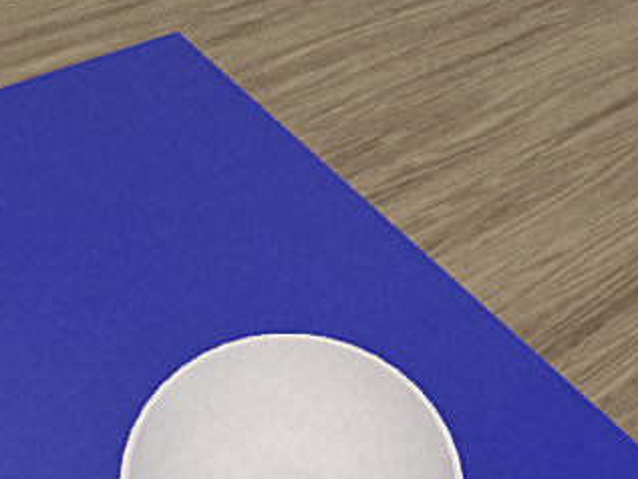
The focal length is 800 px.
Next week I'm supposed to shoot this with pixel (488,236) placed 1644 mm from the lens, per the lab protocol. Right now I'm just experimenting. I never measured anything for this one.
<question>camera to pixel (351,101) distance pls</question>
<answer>1807 mm</answer>
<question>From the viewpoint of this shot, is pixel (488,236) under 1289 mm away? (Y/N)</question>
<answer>N</answer>
